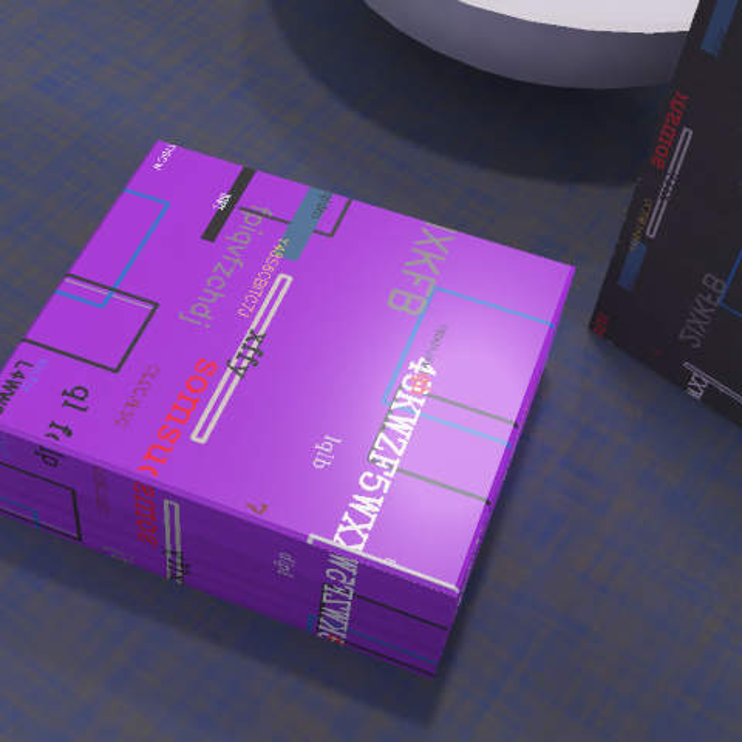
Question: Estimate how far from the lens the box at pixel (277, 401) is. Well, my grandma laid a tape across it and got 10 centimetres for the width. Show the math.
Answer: Actual size ≈ 10.0 cm (as stated)
Edges: (44, 308), (505, 474)
Size in pixels = √((505 − 44)² + (474 − 308)²) = 490 px
Focal length ≈ 1360 px
Distance from the camera = focal length × actual size / size in pixels = 1360 × 10.0 / 490 = 27.8 cm
